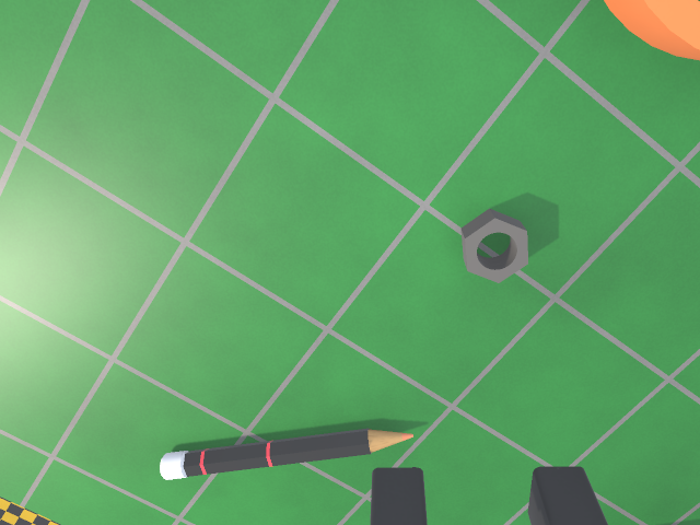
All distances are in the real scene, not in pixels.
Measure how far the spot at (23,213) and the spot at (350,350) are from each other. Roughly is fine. Approximately 12 cm.
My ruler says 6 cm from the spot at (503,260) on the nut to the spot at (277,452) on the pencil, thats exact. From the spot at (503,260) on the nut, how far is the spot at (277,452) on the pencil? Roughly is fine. 6 cm.
